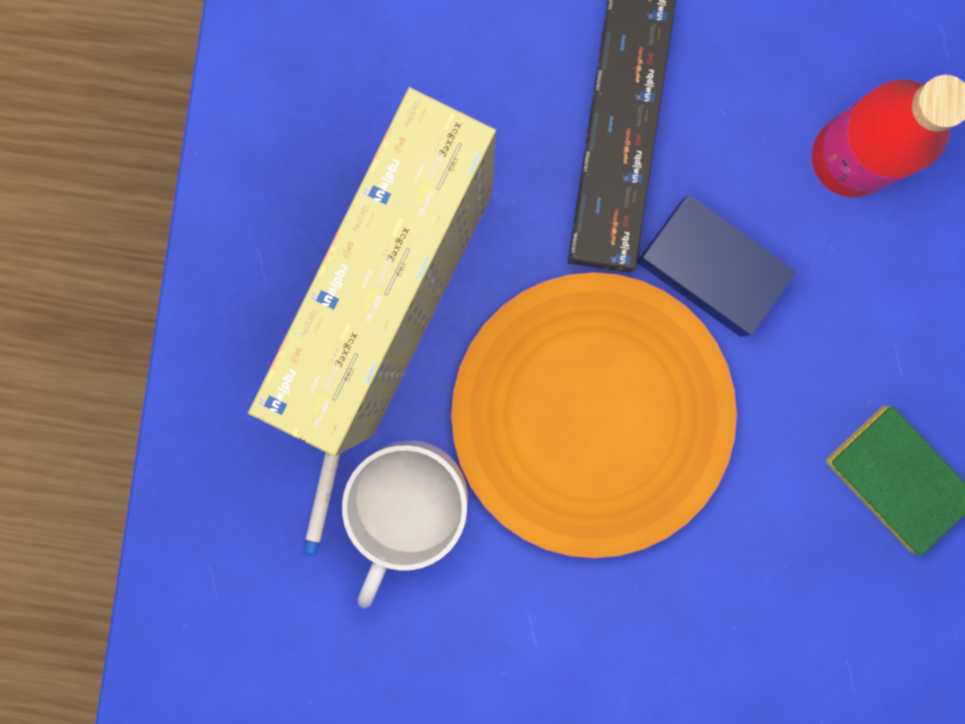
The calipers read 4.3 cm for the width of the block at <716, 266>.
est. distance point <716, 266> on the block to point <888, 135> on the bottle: 11.8 cm
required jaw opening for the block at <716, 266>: 4.3 cm
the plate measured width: 14.5 cm
